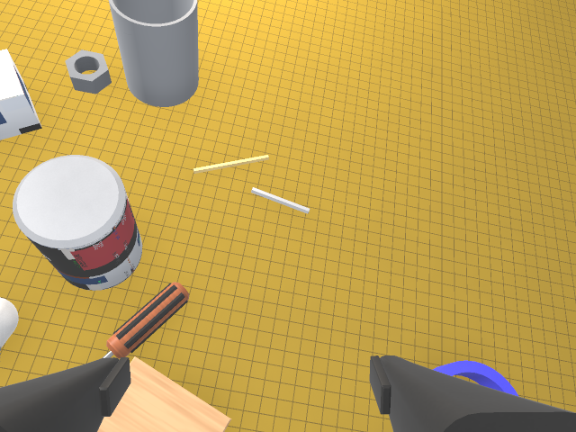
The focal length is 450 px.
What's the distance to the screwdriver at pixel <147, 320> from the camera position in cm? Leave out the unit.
37.6
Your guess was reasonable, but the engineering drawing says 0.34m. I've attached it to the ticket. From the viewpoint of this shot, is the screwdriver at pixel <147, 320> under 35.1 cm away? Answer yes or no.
Yes.
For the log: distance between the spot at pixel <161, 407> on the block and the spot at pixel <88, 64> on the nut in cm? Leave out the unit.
33.5
